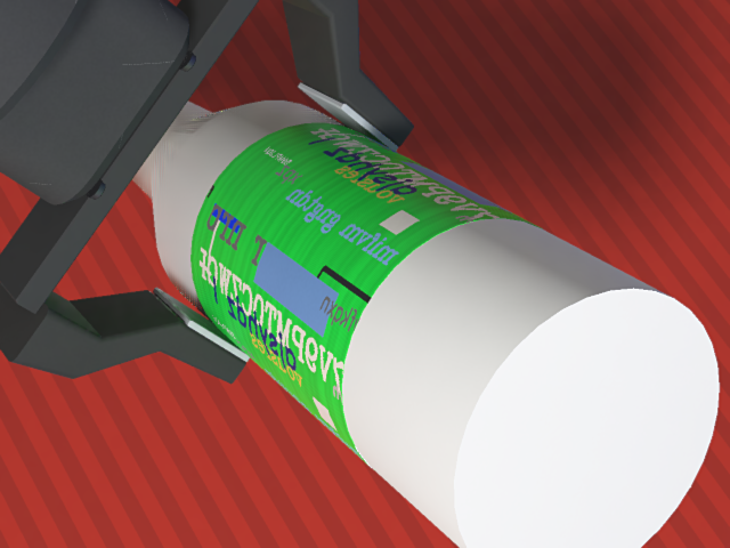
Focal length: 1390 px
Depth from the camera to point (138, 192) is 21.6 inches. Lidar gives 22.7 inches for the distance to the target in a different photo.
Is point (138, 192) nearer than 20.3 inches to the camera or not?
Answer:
No
